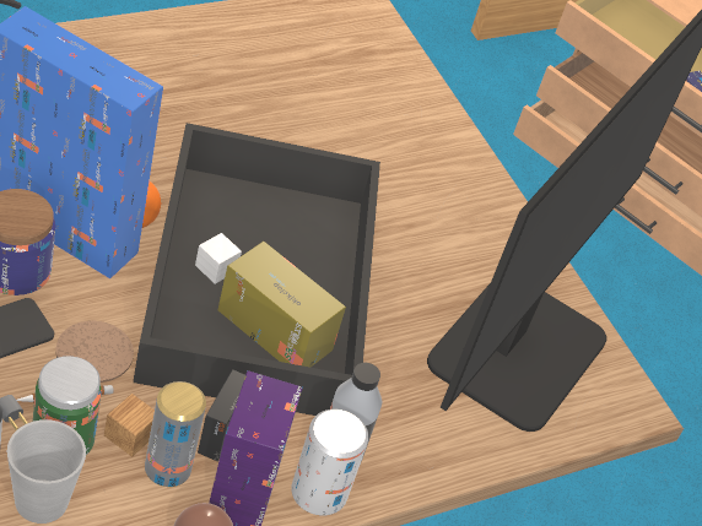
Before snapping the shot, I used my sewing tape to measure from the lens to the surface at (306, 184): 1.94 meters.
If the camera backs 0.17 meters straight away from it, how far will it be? 2.11 meters
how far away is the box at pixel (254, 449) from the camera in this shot 1.5 meters
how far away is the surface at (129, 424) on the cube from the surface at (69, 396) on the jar 0.09 meters
